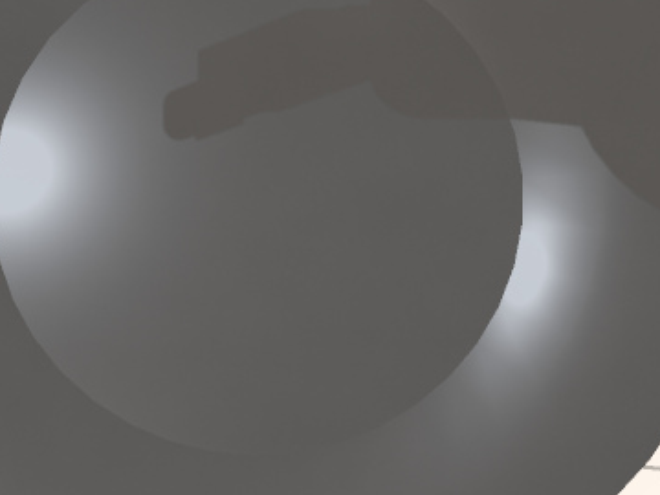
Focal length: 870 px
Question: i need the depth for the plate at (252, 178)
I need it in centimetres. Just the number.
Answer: 19.9

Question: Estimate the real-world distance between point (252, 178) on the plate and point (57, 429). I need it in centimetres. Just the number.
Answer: 7.8

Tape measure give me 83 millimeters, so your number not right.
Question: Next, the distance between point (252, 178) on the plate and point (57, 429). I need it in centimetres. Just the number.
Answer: 8.3

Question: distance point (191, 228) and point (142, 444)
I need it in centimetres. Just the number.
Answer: 6.1

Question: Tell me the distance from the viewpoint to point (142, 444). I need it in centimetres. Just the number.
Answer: 23.1

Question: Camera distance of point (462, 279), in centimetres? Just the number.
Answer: 22.5

